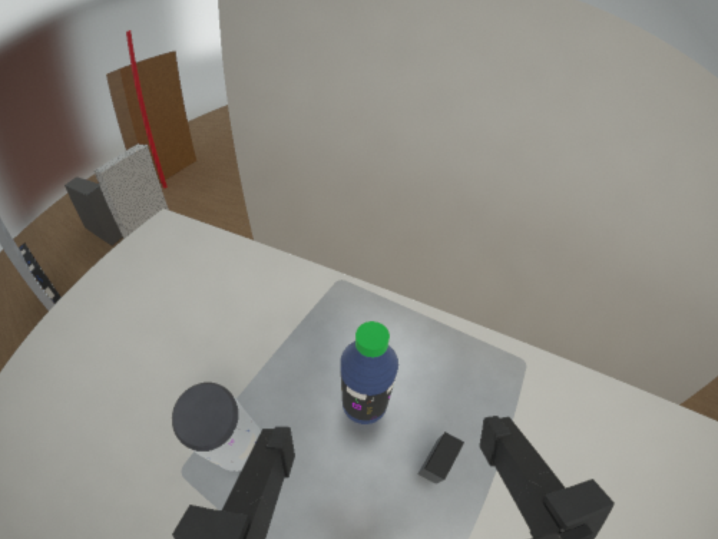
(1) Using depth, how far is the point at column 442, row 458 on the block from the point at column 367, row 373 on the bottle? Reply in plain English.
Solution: About 13.9 centimetres.
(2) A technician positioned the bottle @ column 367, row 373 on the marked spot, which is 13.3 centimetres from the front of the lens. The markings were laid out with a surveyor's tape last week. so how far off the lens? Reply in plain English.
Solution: 13.3 centimetres, as you mentioned.
